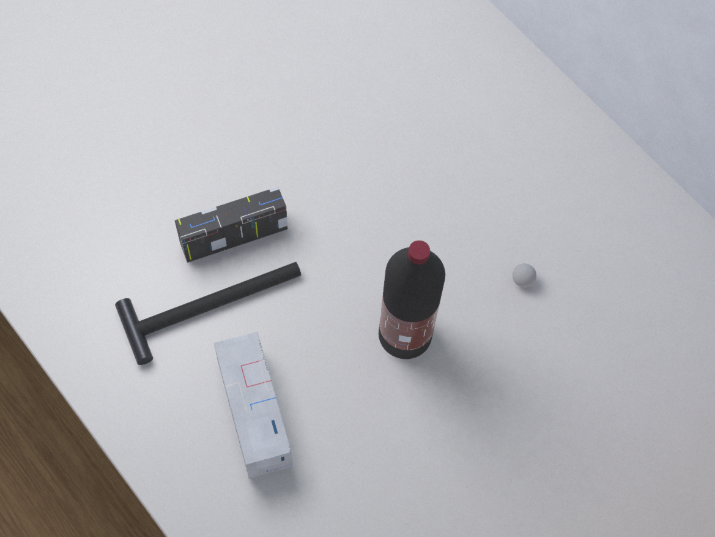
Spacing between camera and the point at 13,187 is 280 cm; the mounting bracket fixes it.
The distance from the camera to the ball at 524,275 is 268 cm.
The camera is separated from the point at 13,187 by 280 cm.
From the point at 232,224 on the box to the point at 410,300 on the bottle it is 51 cm.
